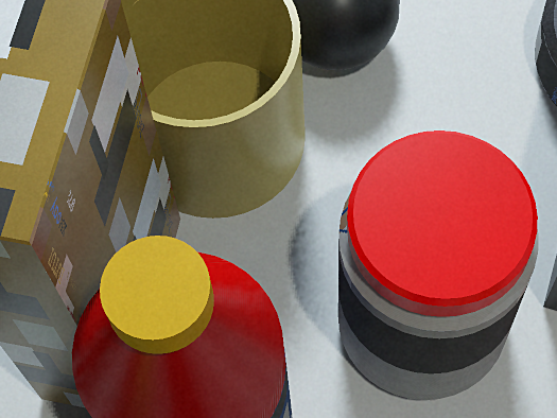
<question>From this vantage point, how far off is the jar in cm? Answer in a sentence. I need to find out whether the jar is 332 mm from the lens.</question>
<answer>Seen from the camera, the jar lies at a depth of 44.6cm.</answer>
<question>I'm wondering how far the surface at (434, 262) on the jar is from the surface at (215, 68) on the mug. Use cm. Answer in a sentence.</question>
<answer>A string stretched from the surface at (215, 68) on the mug to the surface at (434, 262) on the jar would measure 19.8cm.</answer>
